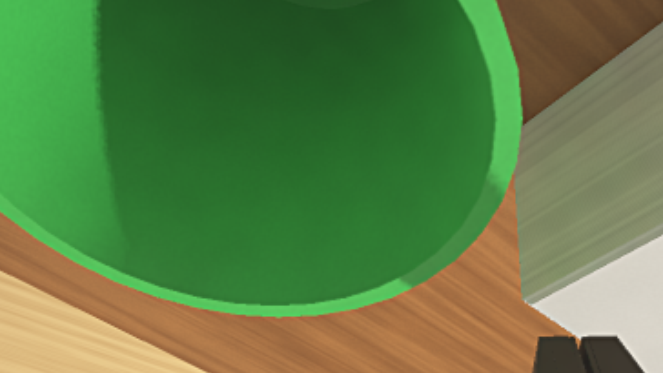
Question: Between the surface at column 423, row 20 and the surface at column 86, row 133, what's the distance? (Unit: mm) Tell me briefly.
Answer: About 64 millimeters, straight-line.

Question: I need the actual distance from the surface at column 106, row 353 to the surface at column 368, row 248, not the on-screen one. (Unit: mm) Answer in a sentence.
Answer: I get 222 millimeters.

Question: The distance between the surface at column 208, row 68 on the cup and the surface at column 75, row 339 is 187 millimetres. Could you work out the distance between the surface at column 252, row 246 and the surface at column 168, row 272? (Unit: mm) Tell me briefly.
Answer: 14 millimeters

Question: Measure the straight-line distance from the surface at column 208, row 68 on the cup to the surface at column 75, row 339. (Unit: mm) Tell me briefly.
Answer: Based on your figure, 187 millimeters.

